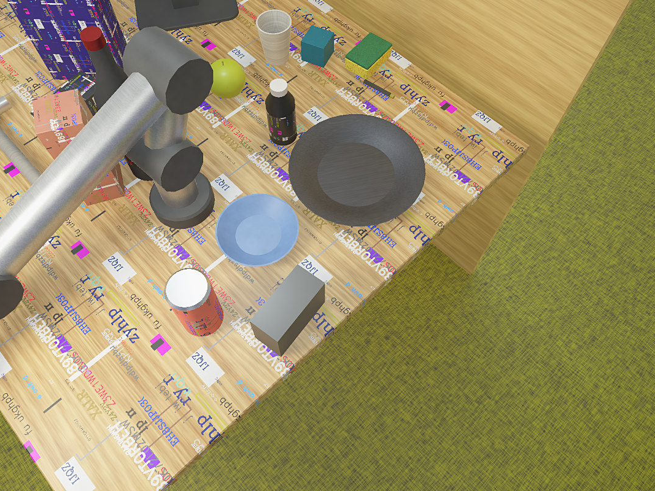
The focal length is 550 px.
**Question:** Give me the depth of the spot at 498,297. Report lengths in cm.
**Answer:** Approximately 160.8 cm

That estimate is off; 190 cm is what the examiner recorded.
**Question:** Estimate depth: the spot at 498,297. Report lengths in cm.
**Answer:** 190 cm

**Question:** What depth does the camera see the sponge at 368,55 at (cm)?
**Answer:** Approximately 129.6 cm

